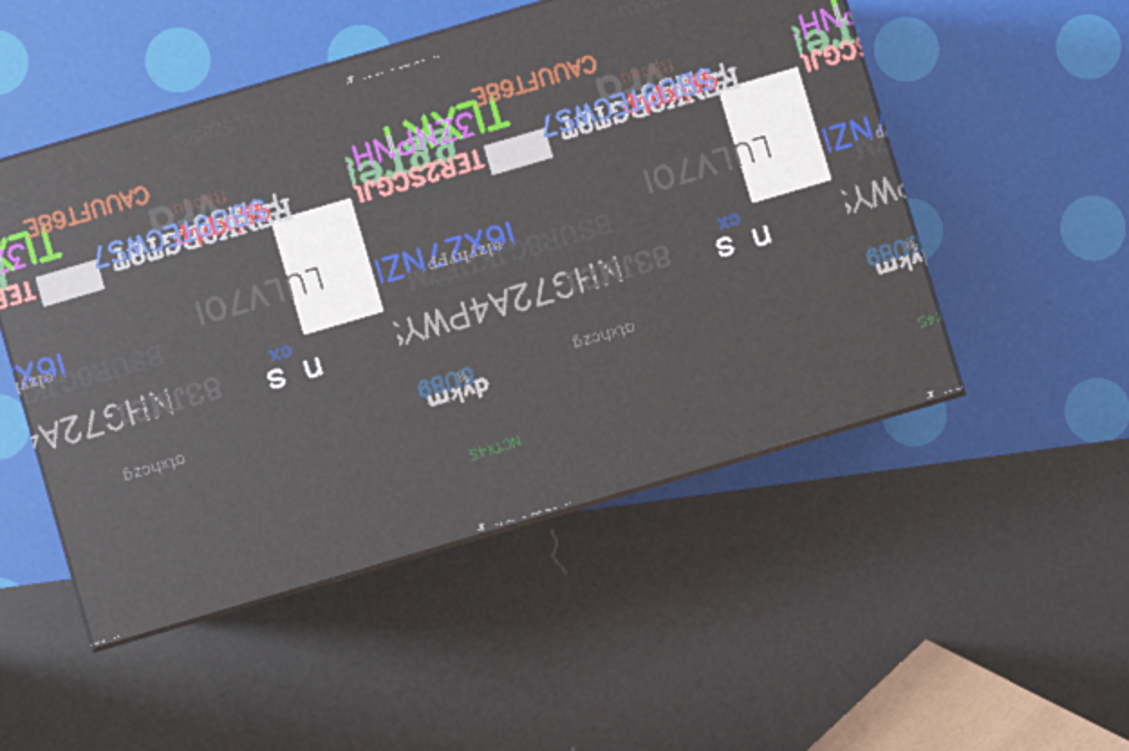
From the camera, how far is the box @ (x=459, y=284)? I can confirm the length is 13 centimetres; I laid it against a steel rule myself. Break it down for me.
True size ≈ 13.0 cm (your figure)
Opposite edges: (23, 412), (893, 156)
Apparent size = √((893 - 23)² + (412 - 156)²) = 907 px
Focal length ≈ 2340 px
Distance = focal length · true size / apparent size = 2340 · 13.0 / 907 = 33.5 cm
